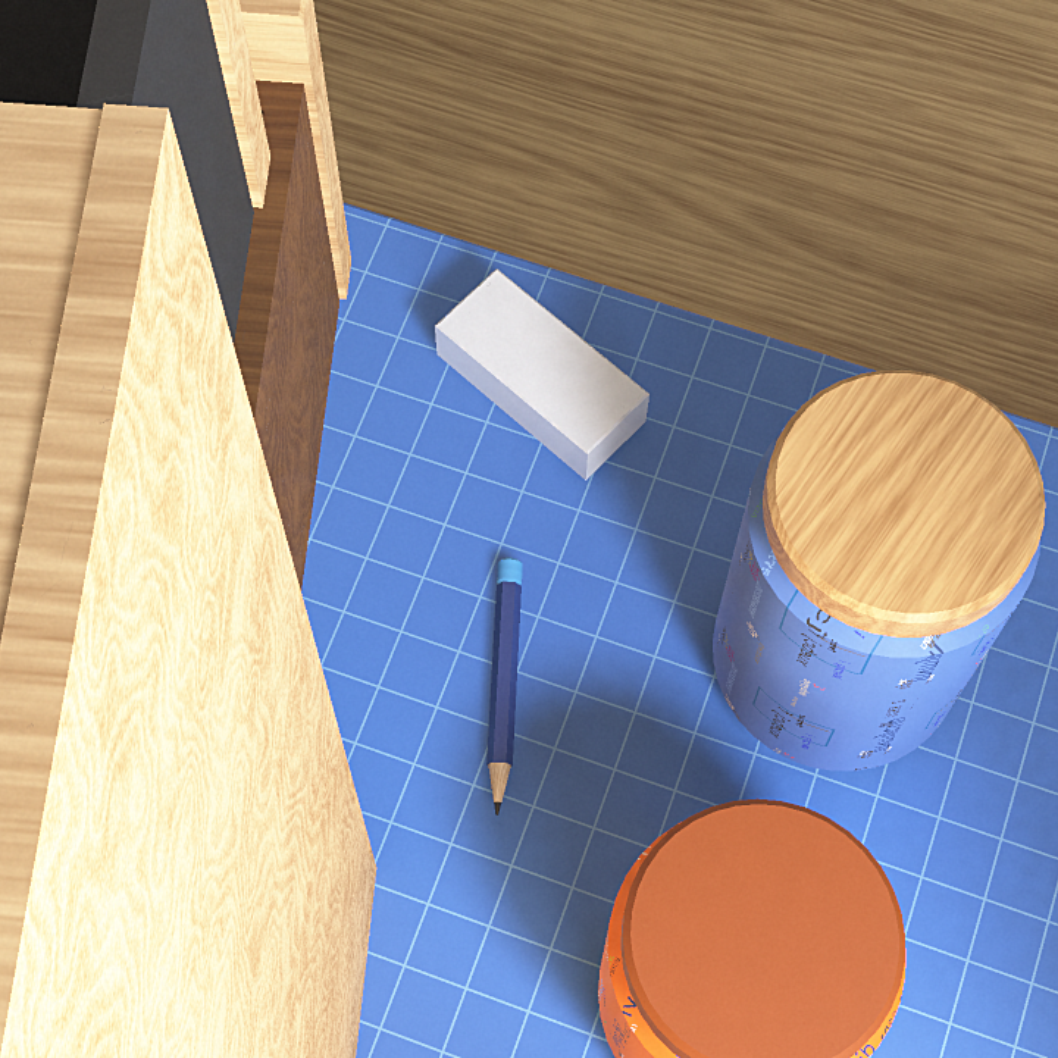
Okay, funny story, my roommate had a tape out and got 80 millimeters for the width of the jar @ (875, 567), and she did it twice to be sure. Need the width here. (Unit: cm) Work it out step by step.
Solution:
Real size ≈ 8.0 cm (from the question)
Answer: 8.0 cm
